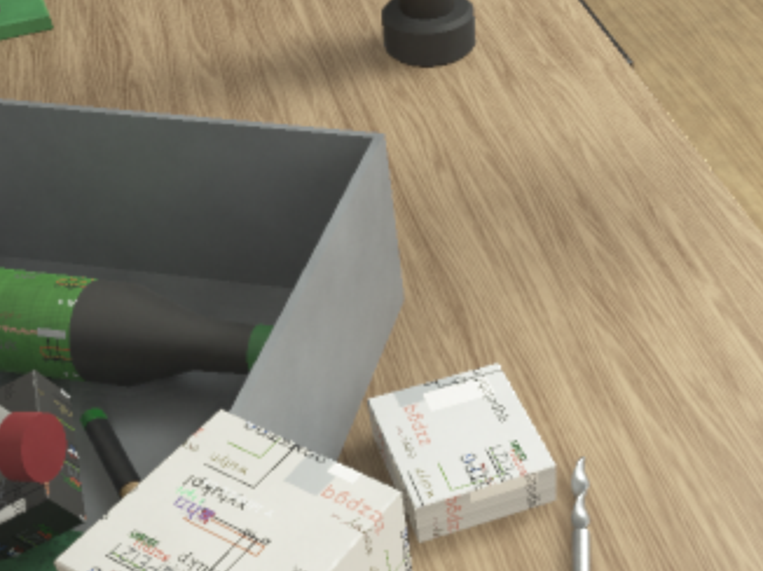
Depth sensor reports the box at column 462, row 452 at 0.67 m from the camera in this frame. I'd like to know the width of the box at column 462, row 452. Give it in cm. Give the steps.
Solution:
Depth ≈ 67.0 cm (from the question)
Edge pixels: (390, 472), (533, 427)
Apparent span = √((533 - 390)² + (472 - 427)²) = 150 px
Focal length ≈ 1170 px
True span = depth × apparent span / focal length = 67.0 × 150 / 1170 = 8.6 cm
